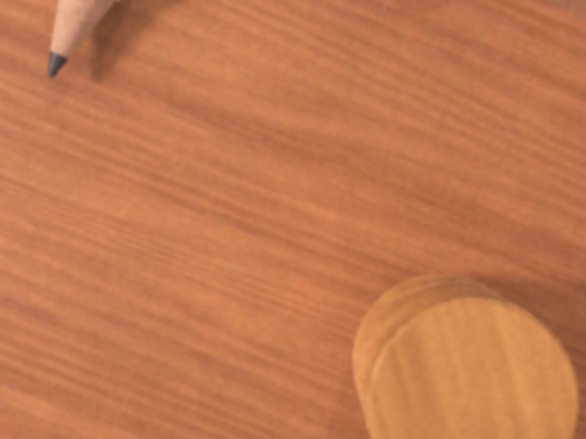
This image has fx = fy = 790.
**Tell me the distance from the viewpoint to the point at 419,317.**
185 millimetres

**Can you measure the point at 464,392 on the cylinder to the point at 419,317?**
21 millimetres

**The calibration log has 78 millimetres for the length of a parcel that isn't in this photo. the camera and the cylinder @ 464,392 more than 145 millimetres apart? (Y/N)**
Y

